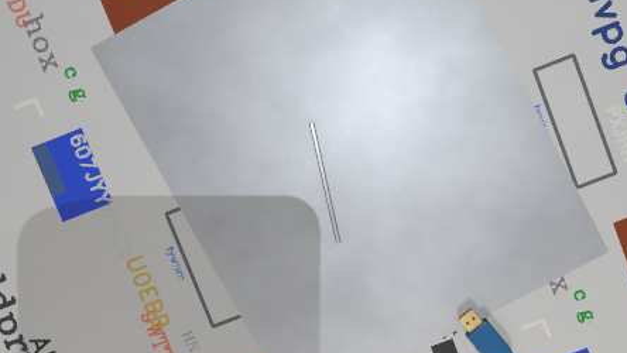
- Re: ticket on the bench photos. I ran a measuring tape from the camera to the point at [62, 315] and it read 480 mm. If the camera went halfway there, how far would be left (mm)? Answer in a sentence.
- That comes to 240 mm.
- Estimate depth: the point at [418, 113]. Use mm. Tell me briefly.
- Depth: 450 mm.
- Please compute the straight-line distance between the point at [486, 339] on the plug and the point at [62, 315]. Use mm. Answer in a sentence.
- It comes to 297 mm.
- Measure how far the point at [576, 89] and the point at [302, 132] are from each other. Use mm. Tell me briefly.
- 189 mm
